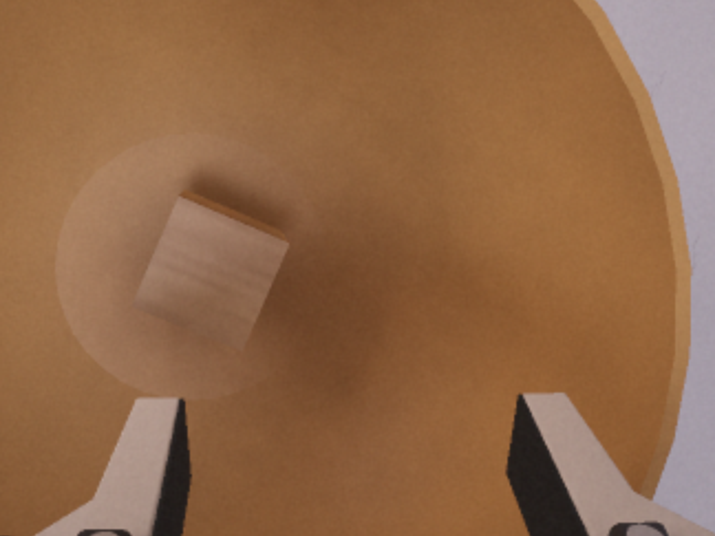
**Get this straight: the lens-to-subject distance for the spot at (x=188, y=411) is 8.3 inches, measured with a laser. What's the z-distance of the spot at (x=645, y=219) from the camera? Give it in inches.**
about 5.7 inches

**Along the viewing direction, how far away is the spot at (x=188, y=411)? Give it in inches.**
8.3 inches

